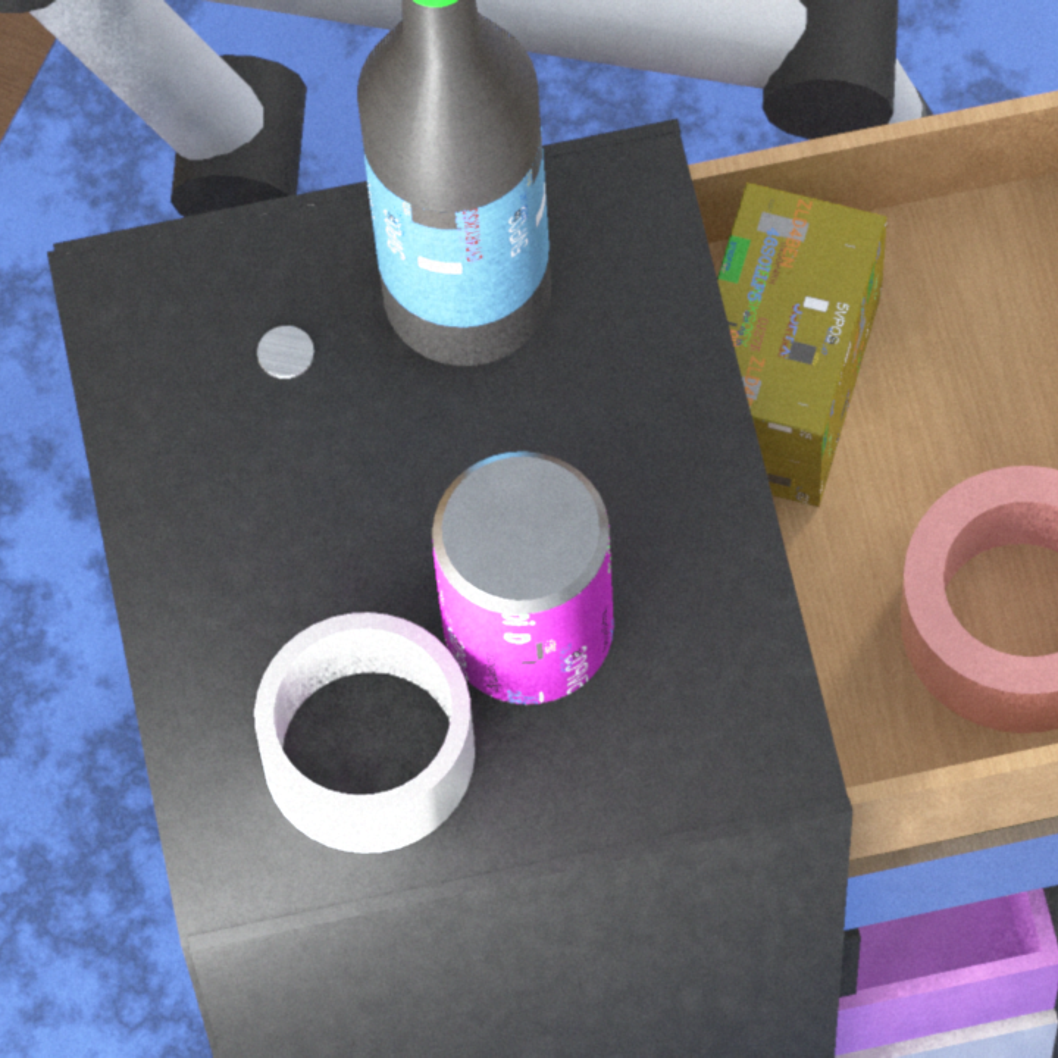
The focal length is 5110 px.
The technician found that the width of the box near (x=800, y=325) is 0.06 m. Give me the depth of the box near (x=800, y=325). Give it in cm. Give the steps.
Physical size: about 6.0 cm (as stated)
Edges: (731, 331), (859, 363)
Size in the image = sqrt((859 - 731)^2 + (363 - 331)^2) = 132 px
Distance = focal length * physical size / size in the image = 5110 * 6.0 / 132 = 232.3 cm
